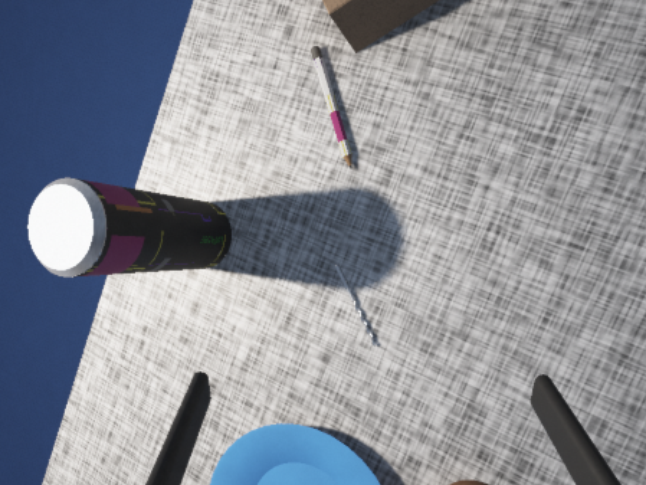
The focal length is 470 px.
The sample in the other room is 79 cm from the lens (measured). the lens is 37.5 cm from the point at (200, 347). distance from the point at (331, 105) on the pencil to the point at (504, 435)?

I get 24.8 cm.

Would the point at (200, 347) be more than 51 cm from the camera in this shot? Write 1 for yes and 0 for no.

0

